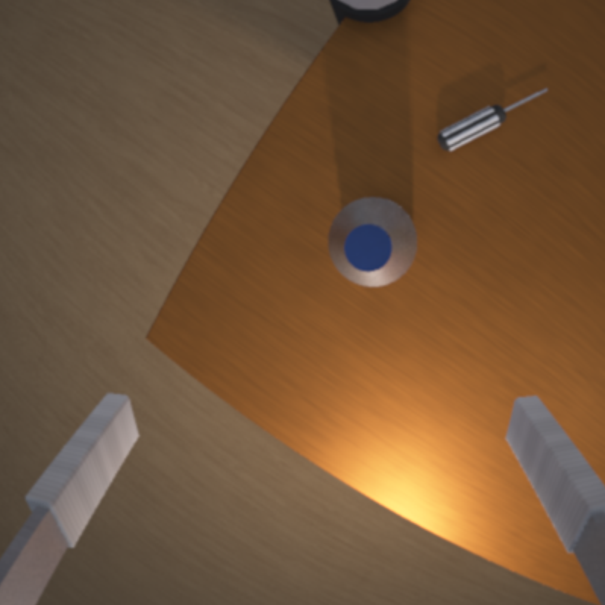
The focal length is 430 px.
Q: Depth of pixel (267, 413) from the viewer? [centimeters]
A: 46.7 centimeters.
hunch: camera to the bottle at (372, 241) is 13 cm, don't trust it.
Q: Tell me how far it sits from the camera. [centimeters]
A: 26.1 centimeters.
